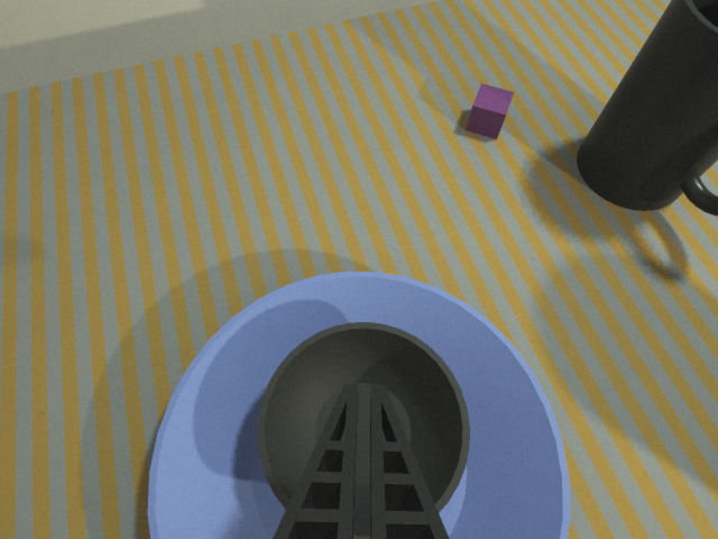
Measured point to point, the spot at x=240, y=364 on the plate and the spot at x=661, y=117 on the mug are 24 centimeters apart.
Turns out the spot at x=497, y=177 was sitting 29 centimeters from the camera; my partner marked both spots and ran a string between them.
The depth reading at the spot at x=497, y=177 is 29 centimeters.
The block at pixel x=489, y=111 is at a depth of 29 centimeters.
